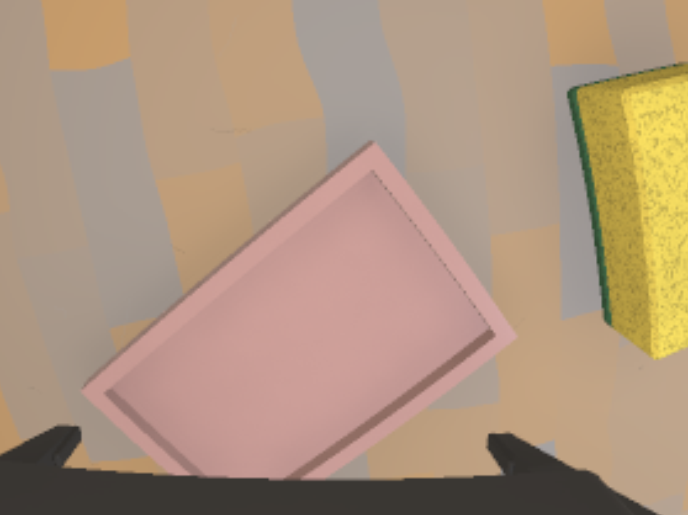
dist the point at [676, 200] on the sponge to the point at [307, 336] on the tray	14 centimeters
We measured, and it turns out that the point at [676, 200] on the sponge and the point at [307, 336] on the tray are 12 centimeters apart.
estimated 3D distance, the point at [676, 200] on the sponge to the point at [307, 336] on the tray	12 centimeters
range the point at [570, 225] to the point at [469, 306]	4 centimeters
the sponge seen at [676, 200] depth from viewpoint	15 centimeters
